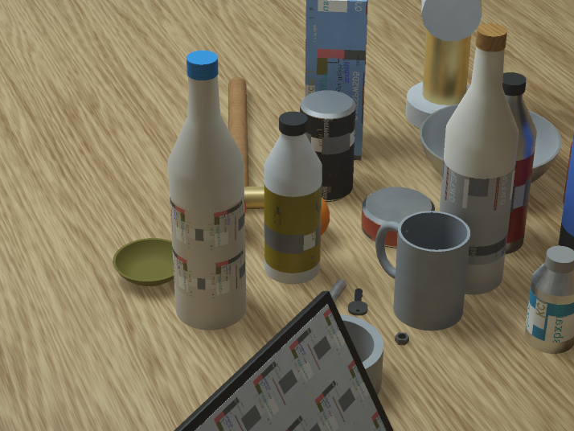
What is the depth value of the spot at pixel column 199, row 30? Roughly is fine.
2 metres
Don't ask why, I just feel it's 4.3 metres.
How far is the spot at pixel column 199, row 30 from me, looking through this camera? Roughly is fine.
2 metres
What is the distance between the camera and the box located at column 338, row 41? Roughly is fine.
1.6 metres
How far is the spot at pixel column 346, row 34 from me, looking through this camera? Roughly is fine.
1.6 metres
